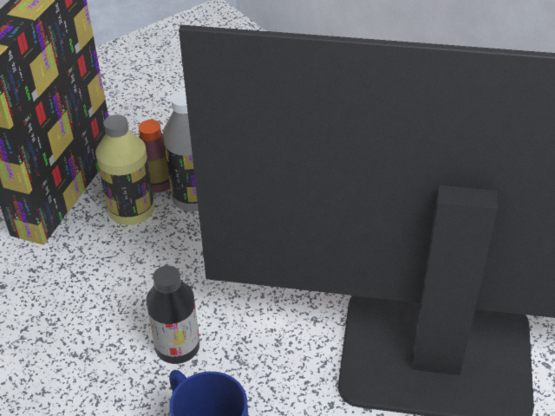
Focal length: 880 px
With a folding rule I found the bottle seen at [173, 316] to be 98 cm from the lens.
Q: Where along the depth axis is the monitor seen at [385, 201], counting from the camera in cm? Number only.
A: 87.6
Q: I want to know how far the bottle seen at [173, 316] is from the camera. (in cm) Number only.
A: 98
